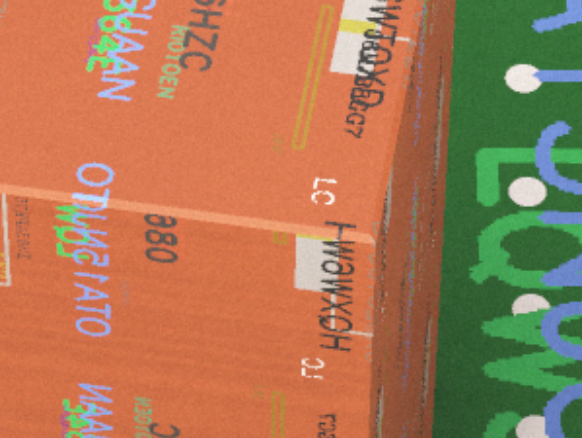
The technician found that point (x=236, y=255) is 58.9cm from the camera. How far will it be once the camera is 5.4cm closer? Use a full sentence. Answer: That would be 53.5cm.
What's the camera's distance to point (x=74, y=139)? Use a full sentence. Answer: Point (x=74, y=139) has a depth from the camera of 59.1cm.
